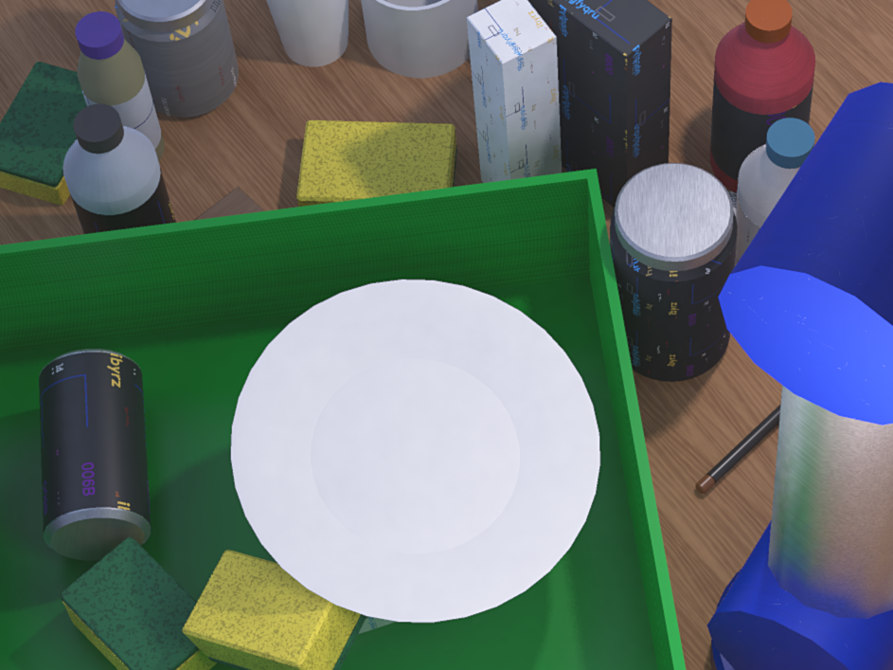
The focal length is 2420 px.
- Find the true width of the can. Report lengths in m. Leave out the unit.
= 0.06
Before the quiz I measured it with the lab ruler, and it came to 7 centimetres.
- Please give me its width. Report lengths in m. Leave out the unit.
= 0.07
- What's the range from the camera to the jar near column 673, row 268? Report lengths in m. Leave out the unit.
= 1.6
